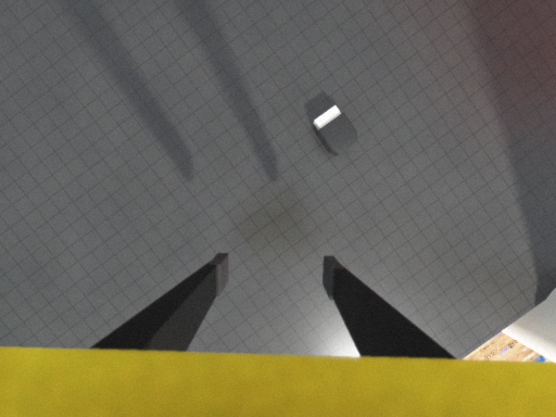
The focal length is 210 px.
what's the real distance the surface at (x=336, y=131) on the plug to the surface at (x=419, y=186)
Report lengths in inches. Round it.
~3 in.
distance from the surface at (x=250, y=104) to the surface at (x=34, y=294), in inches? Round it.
~10 in.
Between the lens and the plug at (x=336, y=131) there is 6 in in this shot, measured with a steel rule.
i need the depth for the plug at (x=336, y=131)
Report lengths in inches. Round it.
6 in.
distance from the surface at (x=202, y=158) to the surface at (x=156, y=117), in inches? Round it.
~2 in.
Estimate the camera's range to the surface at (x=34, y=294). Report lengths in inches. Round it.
~7 in.
